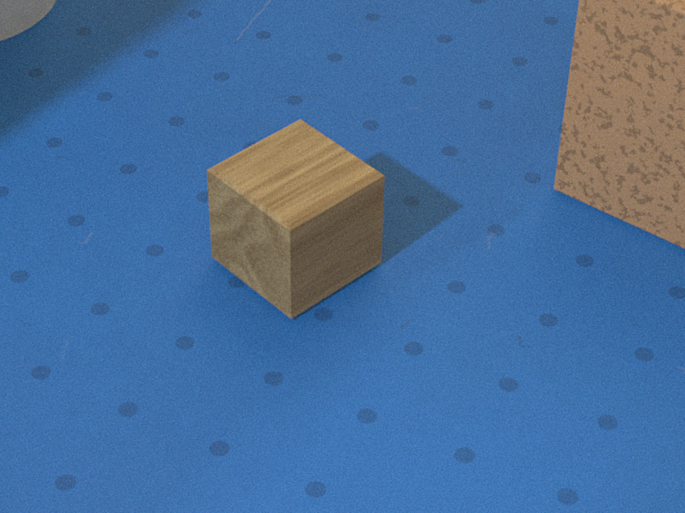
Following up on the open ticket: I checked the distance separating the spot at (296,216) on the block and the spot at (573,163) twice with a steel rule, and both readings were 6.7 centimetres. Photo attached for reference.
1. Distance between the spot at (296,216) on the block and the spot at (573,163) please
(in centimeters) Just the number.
6.7
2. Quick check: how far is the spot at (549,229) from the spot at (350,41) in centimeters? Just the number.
7.8
